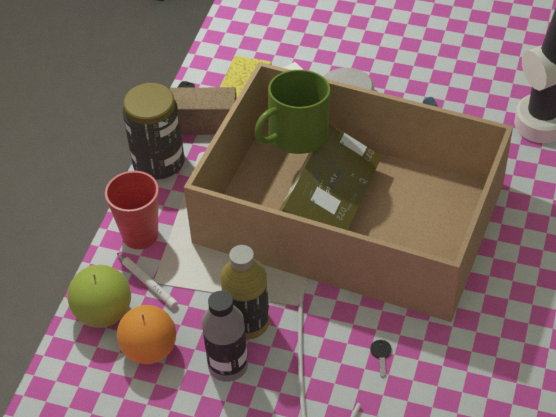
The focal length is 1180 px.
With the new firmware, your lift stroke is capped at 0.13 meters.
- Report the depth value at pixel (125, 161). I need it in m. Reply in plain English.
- 2.99 meters from the camera.
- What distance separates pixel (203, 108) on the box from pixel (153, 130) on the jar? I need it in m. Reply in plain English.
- Looks like 0.13 meters.
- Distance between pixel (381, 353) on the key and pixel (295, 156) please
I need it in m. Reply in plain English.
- Estimated: 0.37 meters.
